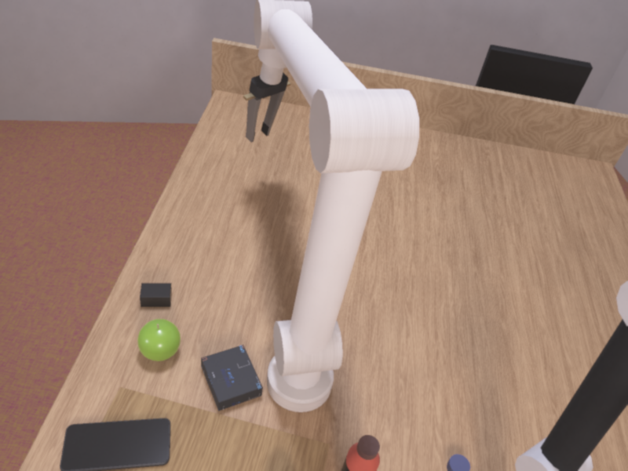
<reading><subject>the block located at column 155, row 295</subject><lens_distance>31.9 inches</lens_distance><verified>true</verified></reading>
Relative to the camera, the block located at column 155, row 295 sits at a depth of 31.9 inches.
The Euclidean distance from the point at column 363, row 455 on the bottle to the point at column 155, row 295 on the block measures 14.6 inches.
